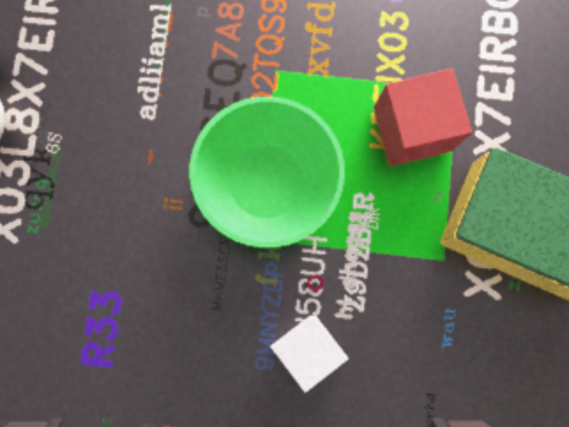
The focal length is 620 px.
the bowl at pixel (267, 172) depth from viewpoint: 388 millimeters
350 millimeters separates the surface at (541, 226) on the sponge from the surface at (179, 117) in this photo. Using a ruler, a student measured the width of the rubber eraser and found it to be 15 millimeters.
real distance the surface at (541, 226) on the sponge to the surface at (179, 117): 350 millimeters
